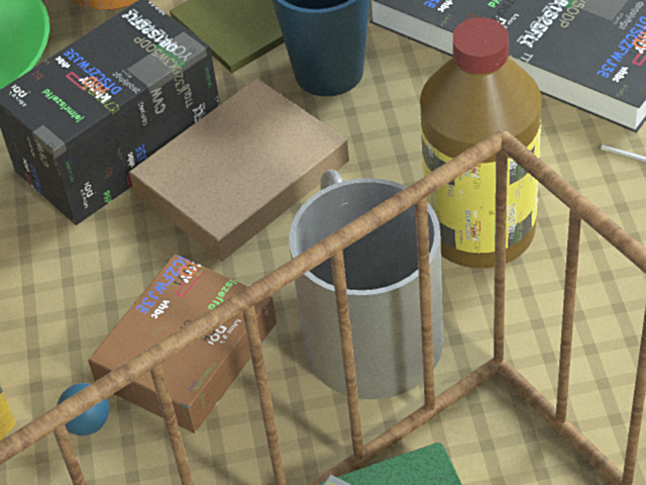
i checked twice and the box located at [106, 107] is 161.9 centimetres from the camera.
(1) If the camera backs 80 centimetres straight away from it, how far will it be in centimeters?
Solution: It works out to 241.9 centimetres.
